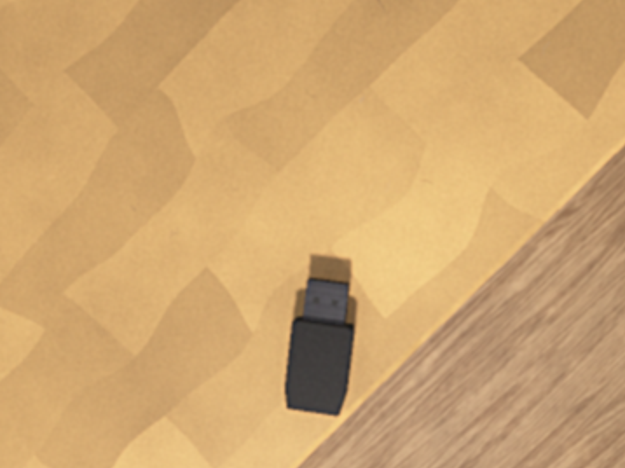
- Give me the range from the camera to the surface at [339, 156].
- The camera is 0.227 m from the surface at [339, 156].
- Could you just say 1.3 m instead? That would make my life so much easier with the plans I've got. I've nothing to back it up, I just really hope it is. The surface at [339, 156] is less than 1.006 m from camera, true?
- Yes
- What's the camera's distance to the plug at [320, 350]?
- Estimated at 0.224 m.
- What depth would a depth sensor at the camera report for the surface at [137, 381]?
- Close to 0.242 m.
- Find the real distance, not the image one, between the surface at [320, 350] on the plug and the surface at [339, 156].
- About 0.055 m.
